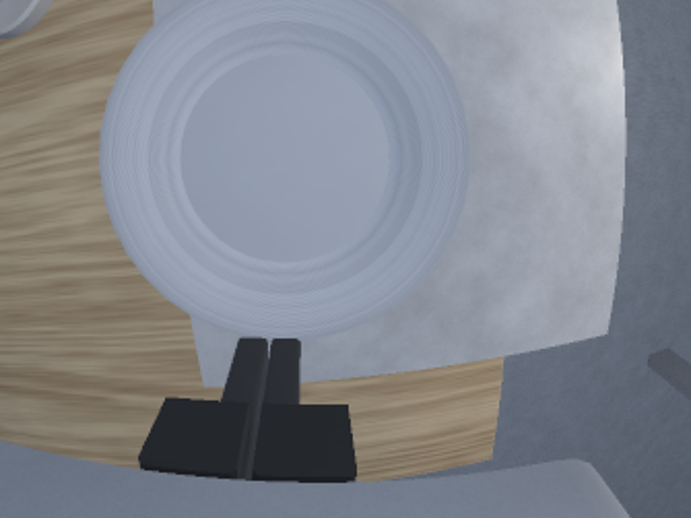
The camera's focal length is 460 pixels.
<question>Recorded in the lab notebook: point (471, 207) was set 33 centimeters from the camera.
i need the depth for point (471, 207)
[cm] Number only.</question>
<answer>33</answer>
